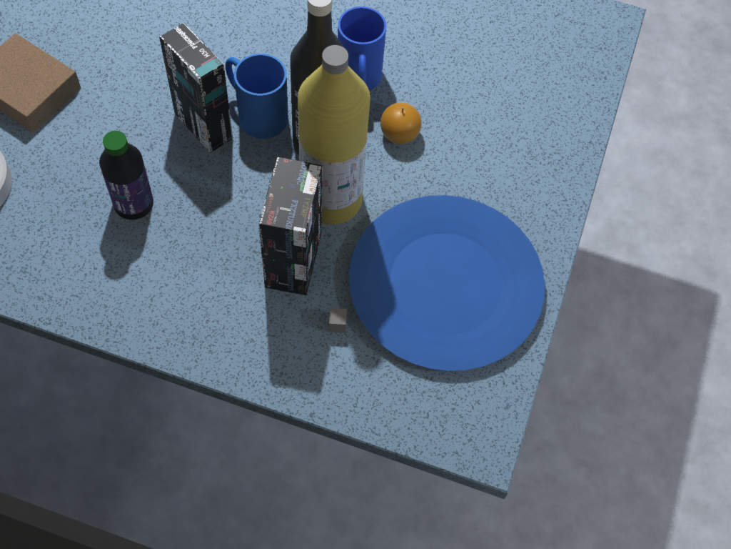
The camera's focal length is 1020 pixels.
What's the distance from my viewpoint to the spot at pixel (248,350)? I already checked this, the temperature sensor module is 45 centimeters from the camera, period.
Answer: 134 centimeters
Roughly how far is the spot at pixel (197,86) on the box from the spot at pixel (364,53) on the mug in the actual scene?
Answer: 25 centimeters
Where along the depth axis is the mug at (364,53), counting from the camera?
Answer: 145 centimeters
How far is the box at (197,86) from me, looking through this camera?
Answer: 135 centimeters
